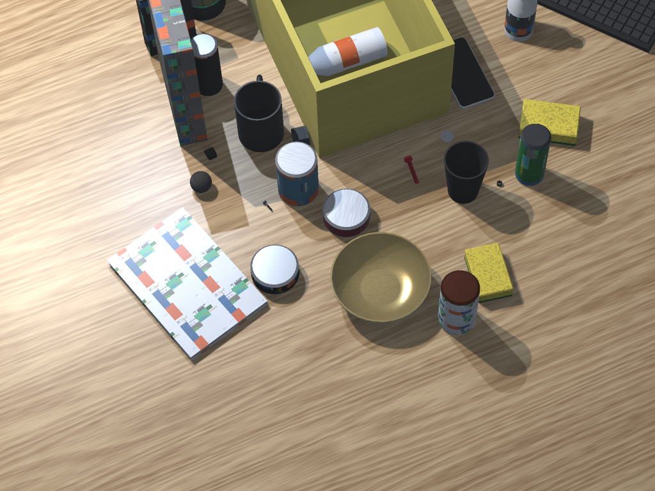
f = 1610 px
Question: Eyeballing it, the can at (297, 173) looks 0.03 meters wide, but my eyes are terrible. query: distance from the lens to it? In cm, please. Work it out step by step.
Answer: Actual size ~ 7.1 cm
Edge pixels: (277, 176), (317, 172)
Apparent size = sqrt((317 - 277)**2 + (176 - 172)**2) = 40 px
Depth = focal length * actual size / apparent size = 1610 * 7.1 / 40 = 285.8 cm
